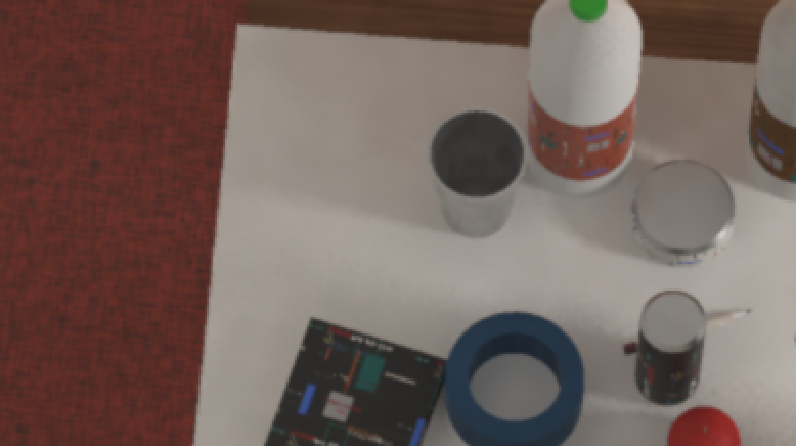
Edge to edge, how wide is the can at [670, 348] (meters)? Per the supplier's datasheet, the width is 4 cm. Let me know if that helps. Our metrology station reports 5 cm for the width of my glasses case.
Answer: 0.04m
